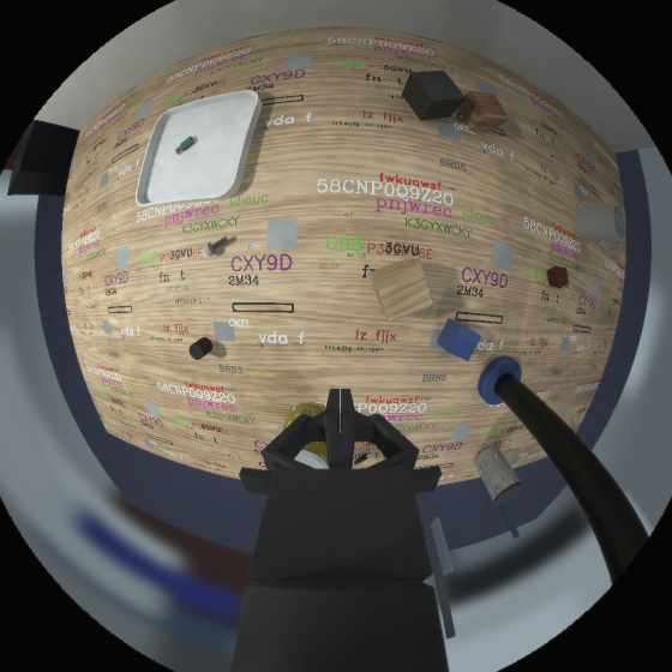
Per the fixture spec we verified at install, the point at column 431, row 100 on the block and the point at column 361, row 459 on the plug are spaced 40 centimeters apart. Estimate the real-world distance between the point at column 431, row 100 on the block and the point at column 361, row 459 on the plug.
That's given as 40 centimeters.
